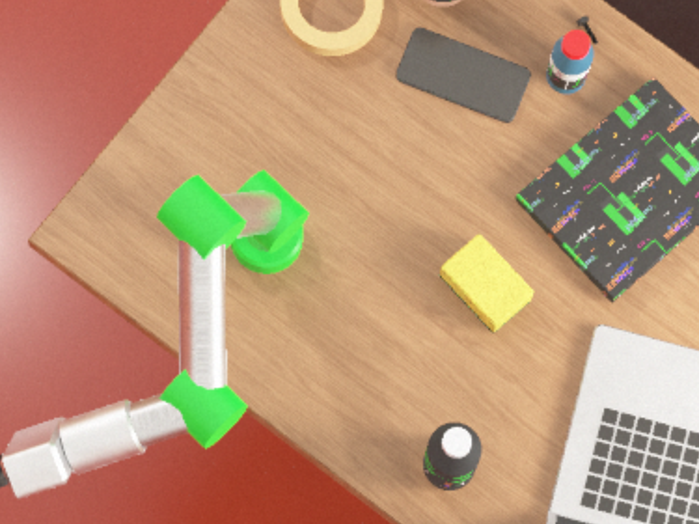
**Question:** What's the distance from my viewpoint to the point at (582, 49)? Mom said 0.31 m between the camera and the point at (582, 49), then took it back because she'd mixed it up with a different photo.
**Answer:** 3.32 m

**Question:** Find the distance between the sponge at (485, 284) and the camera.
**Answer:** 3.32 m

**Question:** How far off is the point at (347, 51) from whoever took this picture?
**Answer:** 3.41 m

